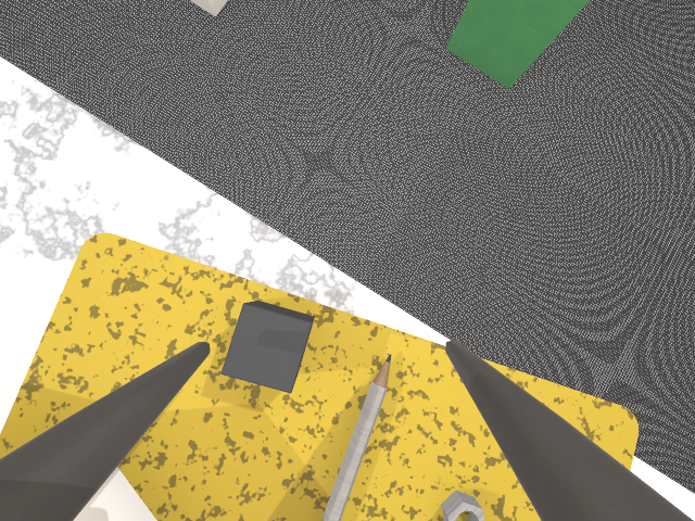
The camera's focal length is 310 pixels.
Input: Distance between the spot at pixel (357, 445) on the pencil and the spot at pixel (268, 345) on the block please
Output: About 76 mm.
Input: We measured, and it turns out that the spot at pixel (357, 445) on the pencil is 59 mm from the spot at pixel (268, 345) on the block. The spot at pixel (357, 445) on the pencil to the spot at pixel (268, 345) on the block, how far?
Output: 59 mm.
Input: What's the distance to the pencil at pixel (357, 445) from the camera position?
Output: About 130 mm.
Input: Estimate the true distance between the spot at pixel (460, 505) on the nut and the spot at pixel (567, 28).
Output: About 1235 mm.
